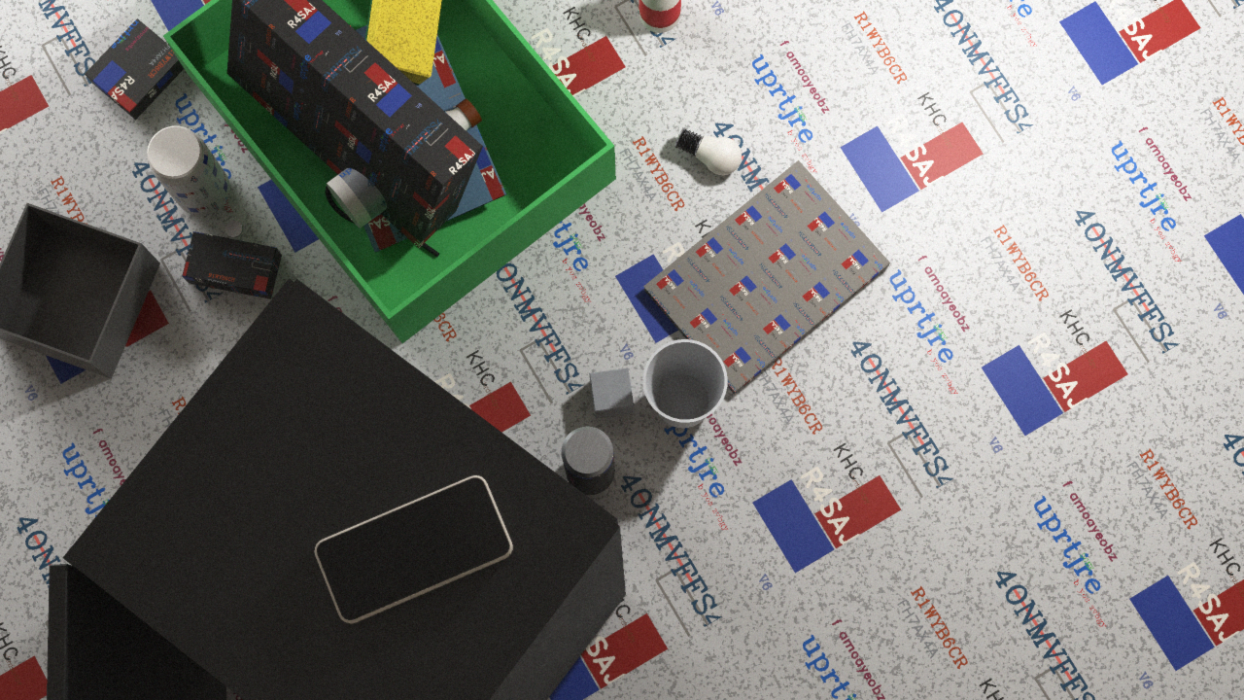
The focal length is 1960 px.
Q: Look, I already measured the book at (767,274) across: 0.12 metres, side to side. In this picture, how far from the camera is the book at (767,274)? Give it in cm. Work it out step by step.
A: Physical size ≈ 12.0 cm, as given
Edge pixels: (722, 222), (811, 329)
Size in the image = √((811 - 722)² + (329 - 222)²) = 139 px
Depth = focal length × physical size / size in the image = 1960 × 12.0 / 139 = 169.2 cm
